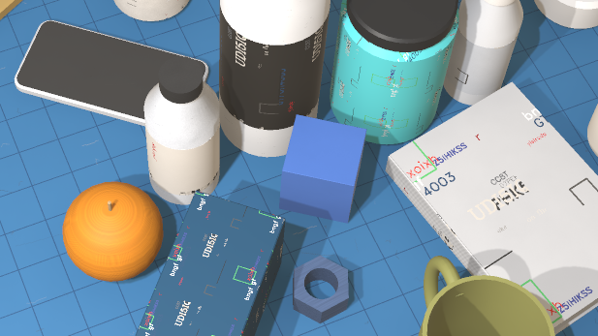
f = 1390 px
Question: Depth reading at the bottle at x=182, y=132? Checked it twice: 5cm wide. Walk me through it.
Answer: True size ≈ 5.0 cm (given)
Edges: (145, 130), (219, 130)
Apparent size = 219 - 145 = 74 px
Depth = focal length · true size / apparent size = 1390 · 5.0 / 74 = 93.9 cm
